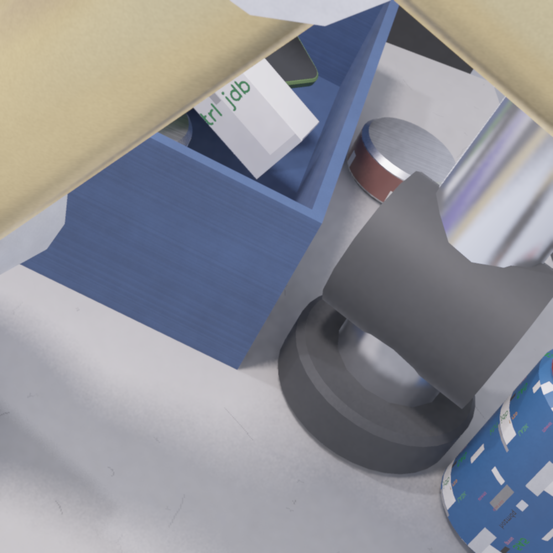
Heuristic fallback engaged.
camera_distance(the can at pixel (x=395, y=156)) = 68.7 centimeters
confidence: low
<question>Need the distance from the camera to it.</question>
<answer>76.7 centimeters.</answer>
